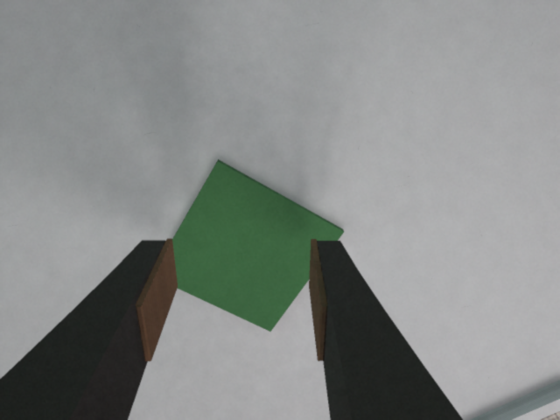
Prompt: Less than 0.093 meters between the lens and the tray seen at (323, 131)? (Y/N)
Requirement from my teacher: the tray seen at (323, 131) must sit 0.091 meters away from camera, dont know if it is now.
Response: N

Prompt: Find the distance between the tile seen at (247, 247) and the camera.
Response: ~0.152 meters

